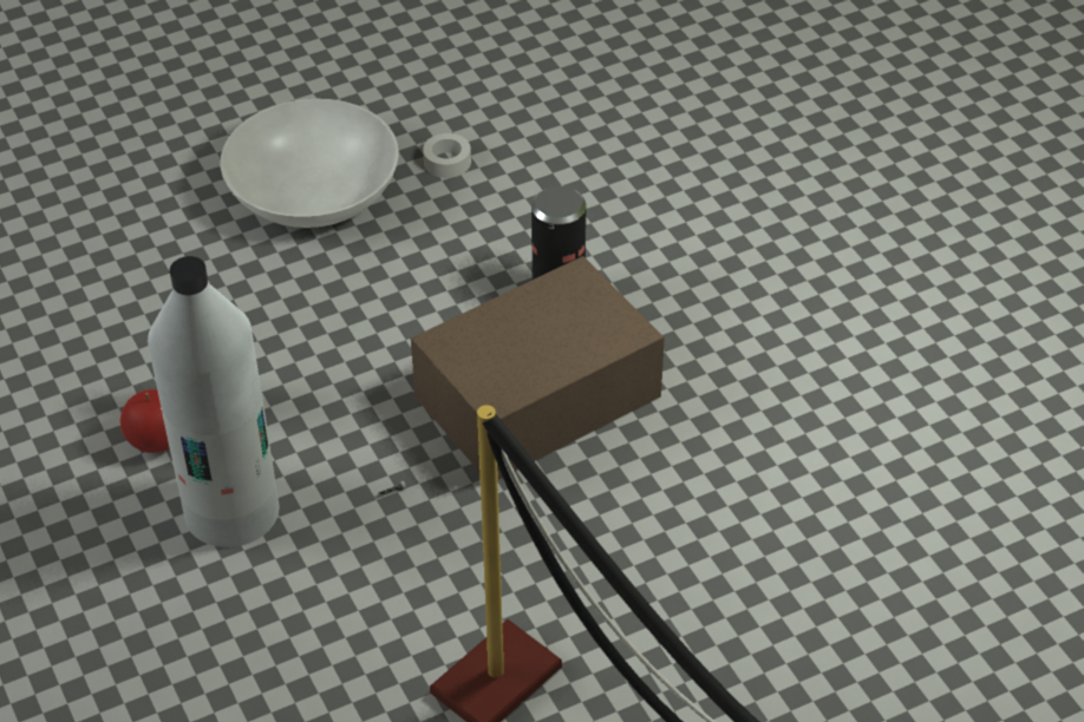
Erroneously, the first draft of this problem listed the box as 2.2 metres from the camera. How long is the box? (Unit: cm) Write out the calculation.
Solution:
Distance from the camera: about 198.8 cm
Opposite edges: (434, 417), (644, 317)
Size in pixels = sqrt((644 - 434)^2 + (417 - 317)^2) = 233 px
Focal length: about 2100 px
Physical size = distance from the camera * size in pixels / focal length = 198.8 * 233 / 2100 = 22.1 cm
